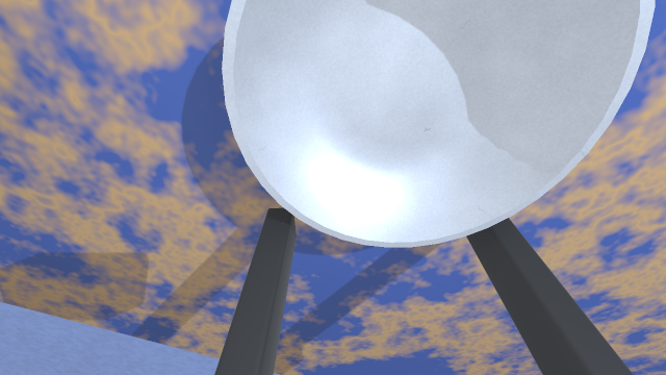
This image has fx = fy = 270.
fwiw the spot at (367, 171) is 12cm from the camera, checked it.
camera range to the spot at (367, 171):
12cm
